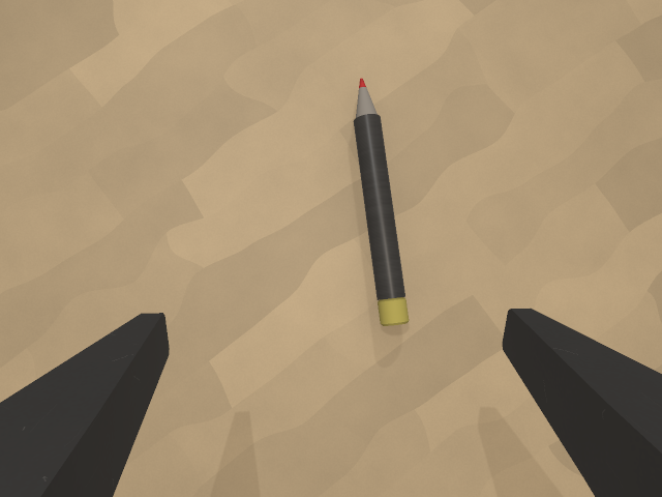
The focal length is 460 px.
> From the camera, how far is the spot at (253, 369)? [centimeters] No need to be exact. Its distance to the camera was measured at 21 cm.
21
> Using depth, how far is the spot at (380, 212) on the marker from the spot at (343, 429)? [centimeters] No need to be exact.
10
